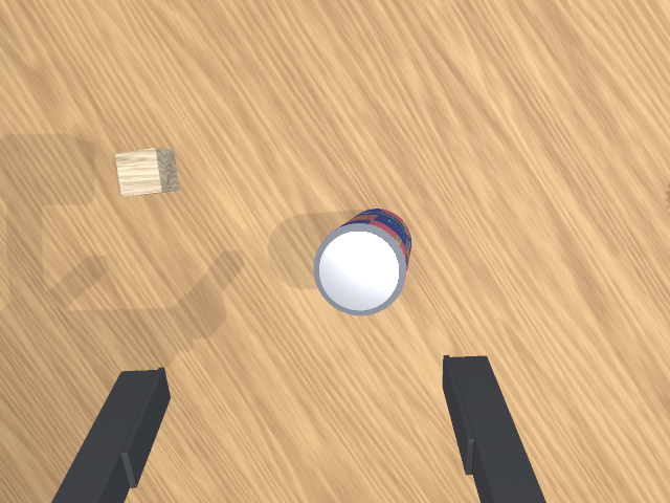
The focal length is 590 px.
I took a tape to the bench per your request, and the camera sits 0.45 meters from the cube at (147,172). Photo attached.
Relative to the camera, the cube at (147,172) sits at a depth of 0.45 meters.
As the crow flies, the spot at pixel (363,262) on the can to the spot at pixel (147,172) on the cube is 0.211 meters.
